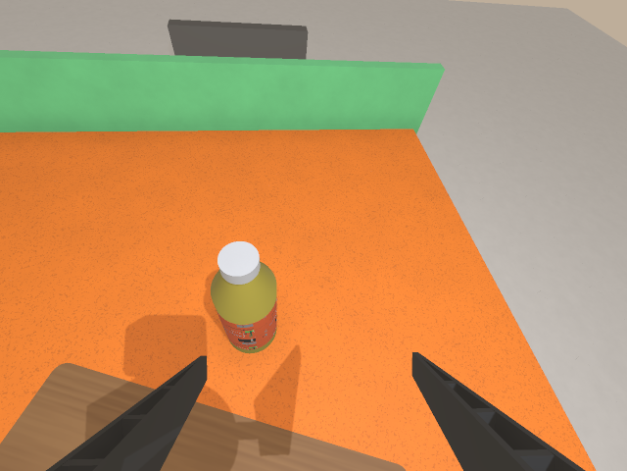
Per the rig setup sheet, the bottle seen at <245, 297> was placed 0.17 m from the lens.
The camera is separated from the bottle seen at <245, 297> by 0.17 m.
